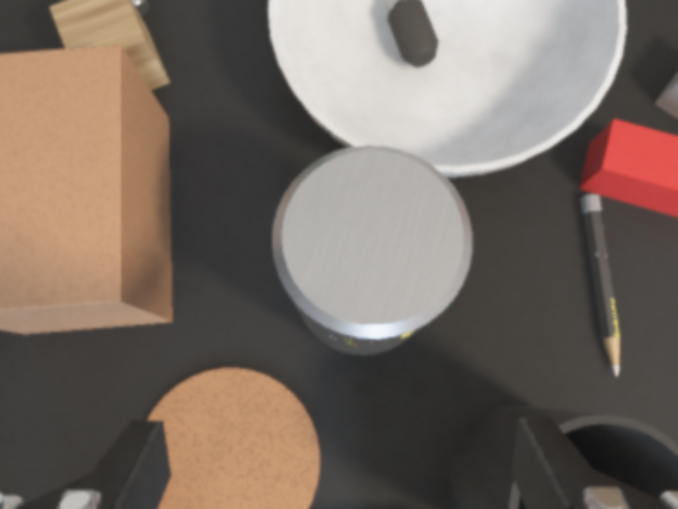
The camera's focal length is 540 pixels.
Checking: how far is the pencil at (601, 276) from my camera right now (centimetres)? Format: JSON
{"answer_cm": 29.3}
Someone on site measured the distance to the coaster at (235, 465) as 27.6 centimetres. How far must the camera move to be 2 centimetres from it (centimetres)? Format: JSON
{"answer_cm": 25.6}
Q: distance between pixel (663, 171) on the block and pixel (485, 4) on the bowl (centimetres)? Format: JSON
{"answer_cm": 14.6}
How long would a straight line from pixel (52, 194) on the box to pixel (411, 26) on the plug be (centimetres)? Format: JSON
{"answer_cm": 21}
